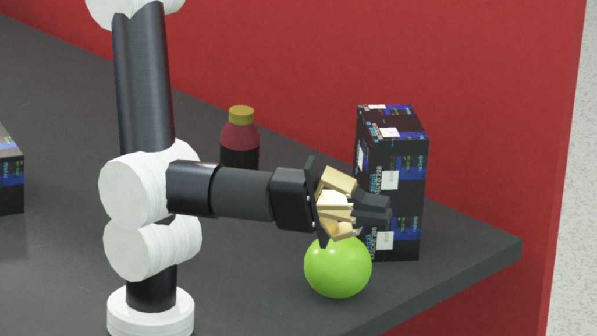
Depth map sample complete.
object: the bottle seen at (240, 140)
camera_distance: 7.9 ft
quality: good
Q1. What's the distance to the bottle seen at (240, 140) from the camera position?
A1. 7.9 ft

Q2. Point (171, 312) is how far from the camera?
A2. 7 ft

